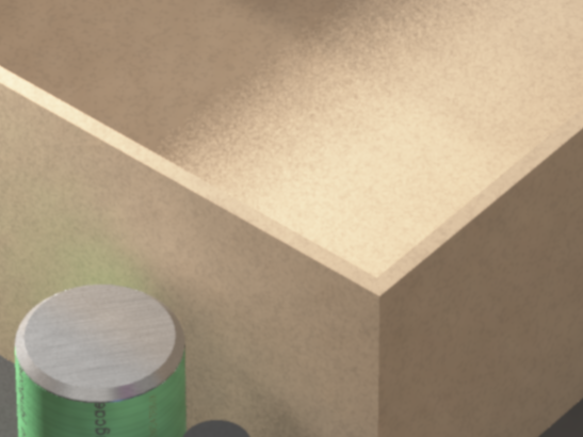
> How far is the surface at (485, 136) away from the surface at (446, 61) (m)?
0.06 meters
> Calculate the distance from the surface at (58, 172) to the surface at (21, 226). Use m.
0.05 meters
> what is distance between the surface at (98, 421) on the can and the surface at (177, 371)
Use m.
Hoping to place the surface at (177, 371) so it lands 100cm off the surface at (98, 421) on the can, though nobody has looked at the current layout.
0.04 meters
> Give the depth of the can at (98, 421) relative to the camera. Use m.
2.61 meters
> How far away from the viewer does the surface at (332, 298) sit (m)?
2.59 meters
